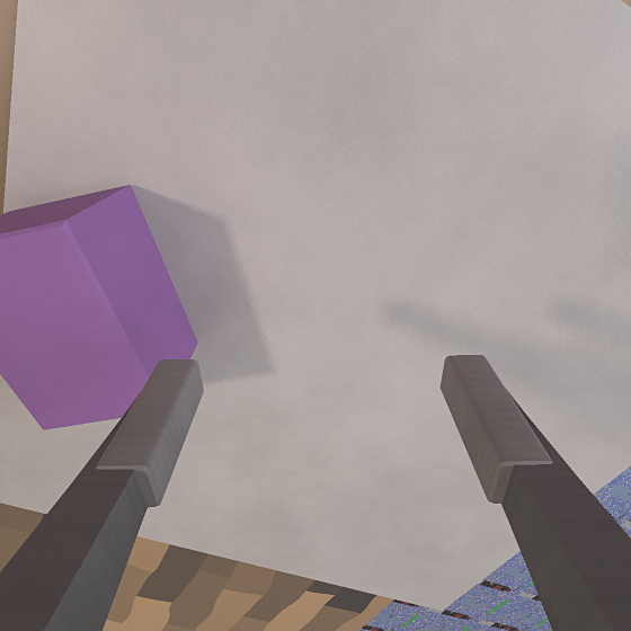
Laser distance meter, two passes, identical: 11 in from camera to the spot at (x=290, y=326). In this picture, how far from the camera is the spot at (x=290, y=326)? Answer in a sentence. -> It's 11 in away.
